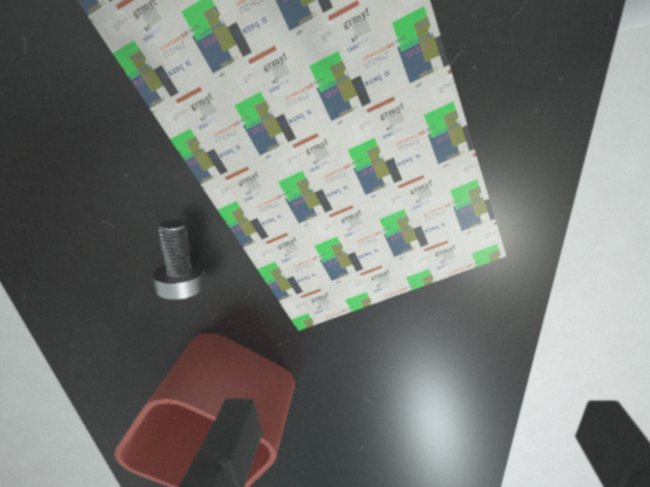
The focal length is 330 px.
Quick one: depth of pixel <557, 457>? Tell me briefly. 128.3 centimetres.
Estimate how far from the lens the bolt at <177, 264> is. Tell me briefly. Close to 28.7 centimetres.
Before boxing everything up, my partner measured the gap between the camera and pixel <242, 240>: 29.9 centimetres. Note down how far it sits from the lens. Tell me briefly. 29.9 centimetres.
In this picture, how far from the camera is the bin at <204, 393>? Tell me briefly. 29.5 centimetres from the camera.
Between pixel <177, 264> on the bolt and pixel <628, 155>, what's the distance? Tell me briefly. Straight line: 106.8 centimetres.
